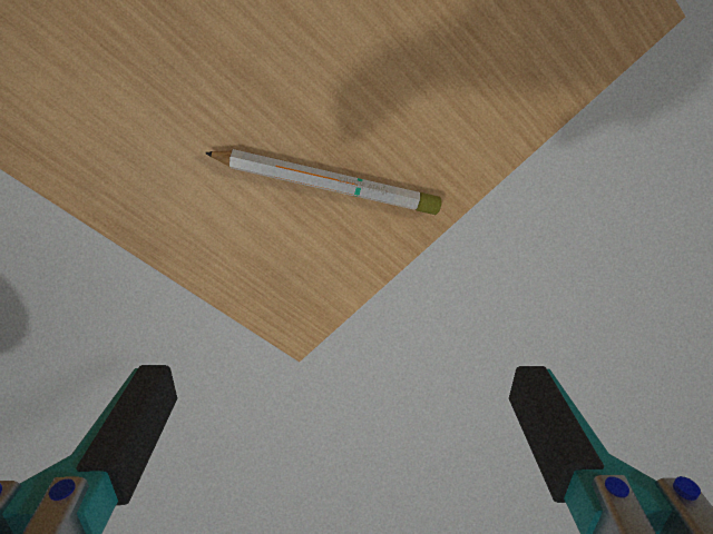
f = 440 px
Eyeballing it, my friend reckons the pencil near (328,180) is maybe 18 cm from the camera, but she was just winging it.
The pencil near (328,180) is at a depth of 23.9 cm.
